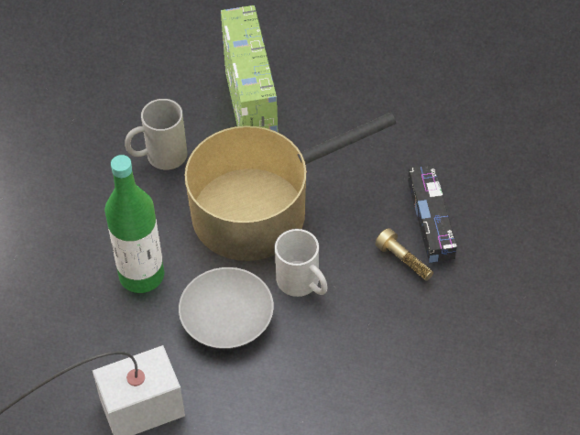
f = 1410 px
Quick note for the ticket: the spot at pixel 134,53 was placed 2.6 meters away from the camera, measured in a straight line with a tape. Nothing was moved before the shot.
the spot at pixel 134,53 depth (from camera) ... 2.6 meters.
